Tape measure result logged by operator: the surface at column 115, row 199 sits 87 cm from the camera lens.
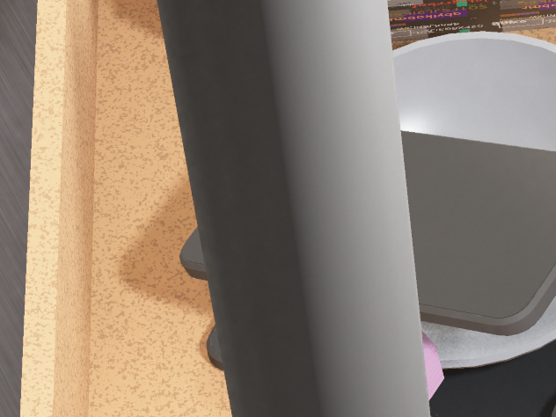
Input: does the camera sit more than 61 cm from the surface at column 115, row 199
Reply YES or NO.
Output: YES
